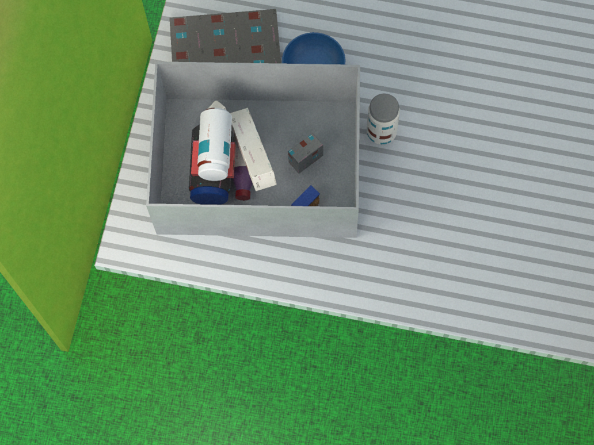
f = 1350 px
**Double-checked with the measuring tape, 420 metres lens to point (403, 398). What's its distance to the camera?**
About 3.47 metres, going by the photo. Is 420 metres a typo?

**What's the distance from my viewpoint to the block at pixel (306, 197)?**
2.68 metres or so.

